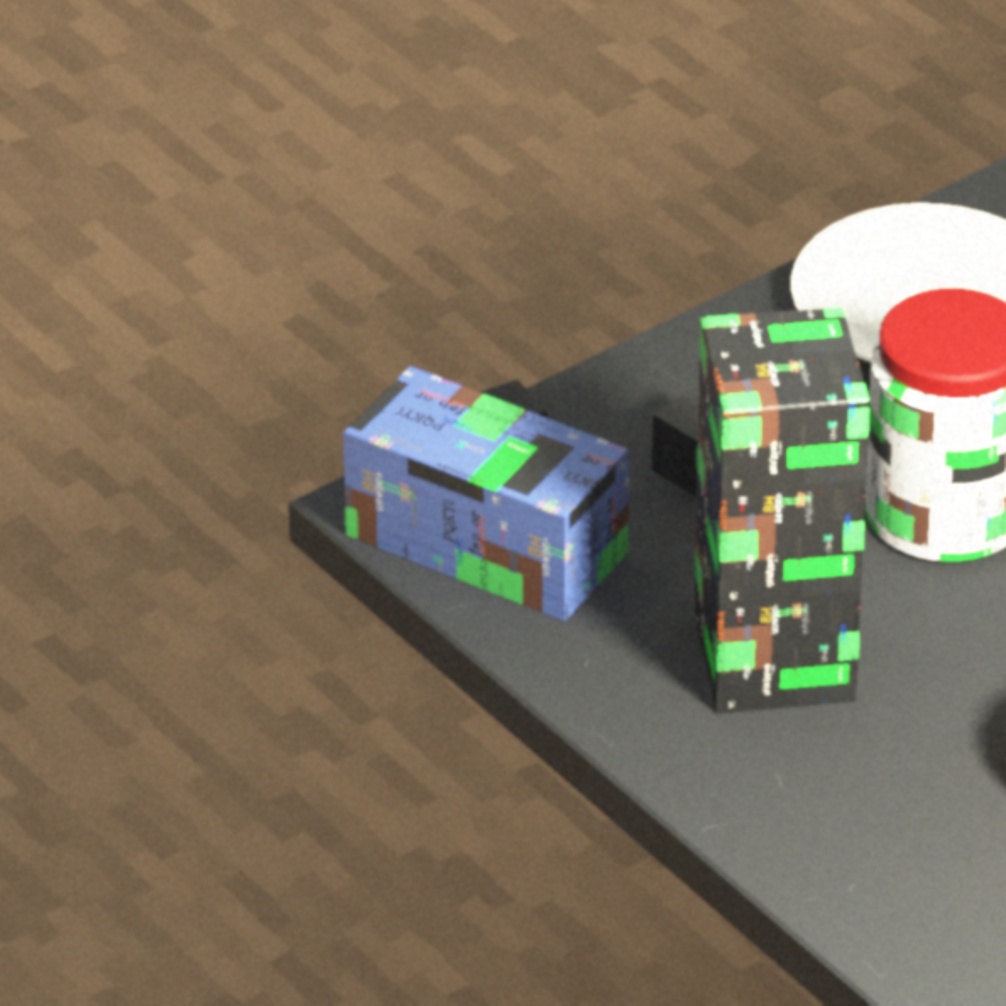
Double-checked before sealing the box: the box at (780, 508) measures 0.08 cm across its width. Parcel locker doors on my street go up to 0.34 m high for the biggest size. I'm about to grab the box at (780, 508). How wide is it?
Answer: 0.08 cm can't be right. It looks like about 0.08 m.
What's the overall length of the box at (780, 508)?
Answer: Somewhere around 0.21 m.
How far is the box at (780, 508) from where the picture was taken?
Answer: Approximately 2.85 m.
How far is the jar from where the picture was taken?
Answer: Around 2.95 m.
